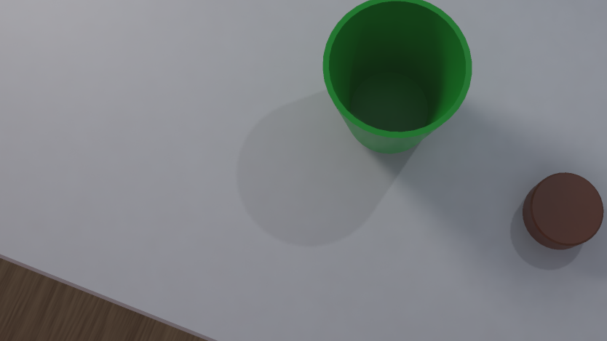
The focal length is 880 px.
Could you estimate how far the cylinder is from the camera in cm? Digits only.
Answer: 47.8
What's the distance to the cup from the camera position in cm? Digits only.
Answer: 51.9
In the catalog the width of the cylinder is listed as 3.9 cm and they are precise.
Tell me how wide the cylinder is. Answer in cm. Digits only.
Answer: 3.9
